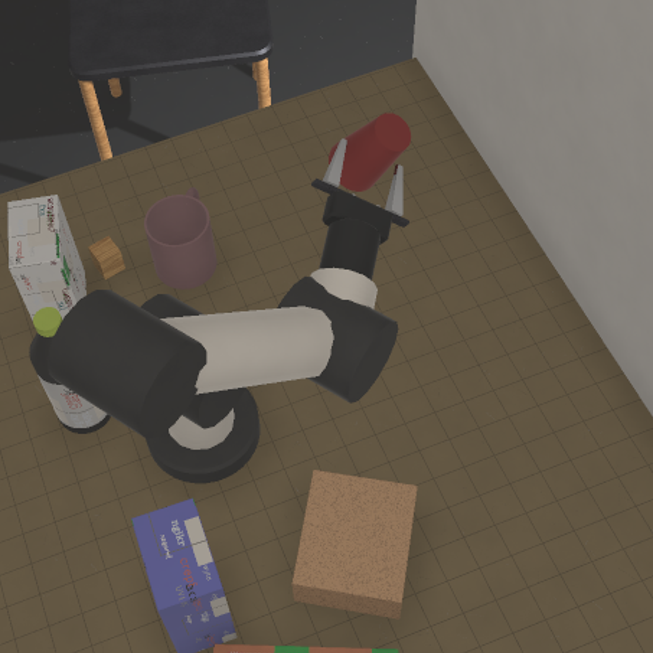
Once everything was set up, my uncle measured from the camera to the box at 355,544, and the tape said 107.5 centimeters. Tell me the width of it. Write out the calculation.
Depth ≈ 107.5 cm (from the question)
Edges: (301, 534), (407, 552)
Apparent span = √((407 − 301)² + (552 − 534)²) = 108 px
Focal length ≈ 1080 px
Physical span = depth × apparent span / focal length = 107.5 × 108 / 1080 = 10.8 cm
